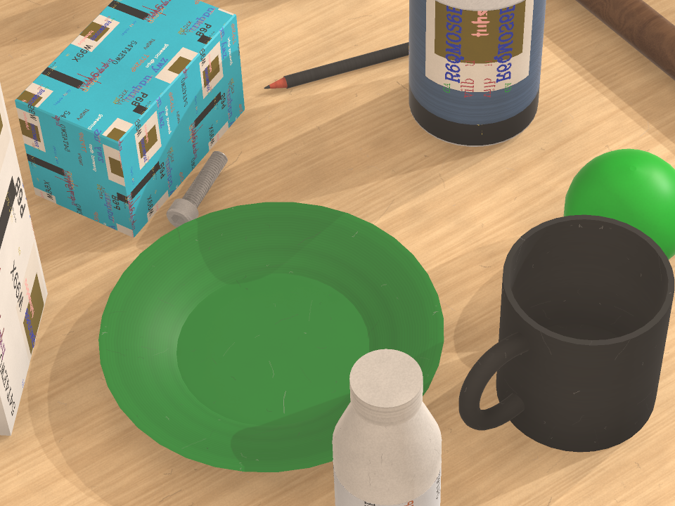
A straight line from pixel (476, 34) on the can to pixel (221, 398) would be 9.2 inches long.
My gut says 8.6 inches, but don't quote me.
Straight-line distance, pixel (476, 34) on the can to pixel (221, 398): 9.2 inches.
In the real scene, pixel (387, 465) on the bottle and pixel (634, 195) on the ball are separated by 9.4 inches, point to point.
